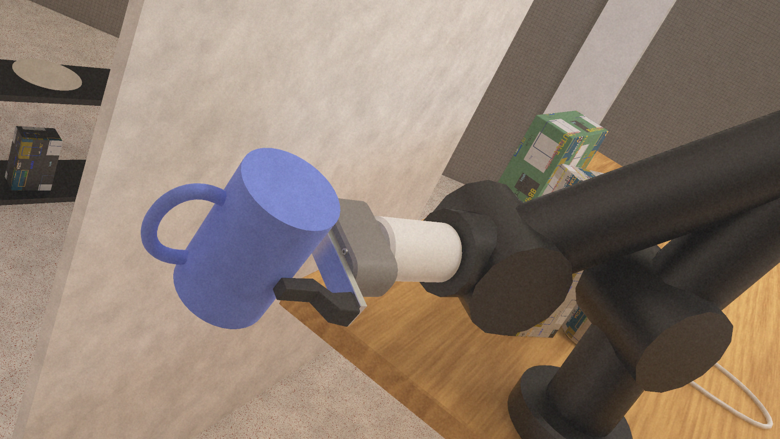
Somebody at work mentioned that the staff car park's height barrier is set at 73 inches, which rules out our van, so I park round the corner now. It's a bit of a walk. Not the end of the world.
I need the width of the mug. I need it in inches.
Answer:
4.7 inches
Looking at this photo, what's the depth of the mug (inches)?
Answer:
17.3 inches
